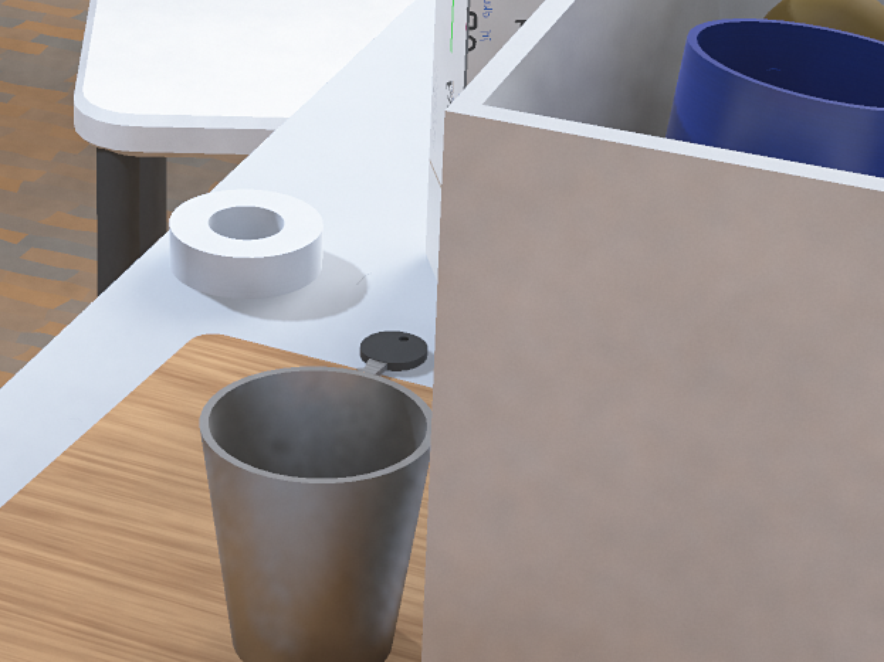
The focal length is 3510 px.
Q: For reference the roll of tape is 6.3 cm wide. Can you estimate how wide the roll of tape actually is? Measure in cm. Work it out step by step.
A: Real span ≈ 6.3 cm, as given
So the width is 6.3 cm.
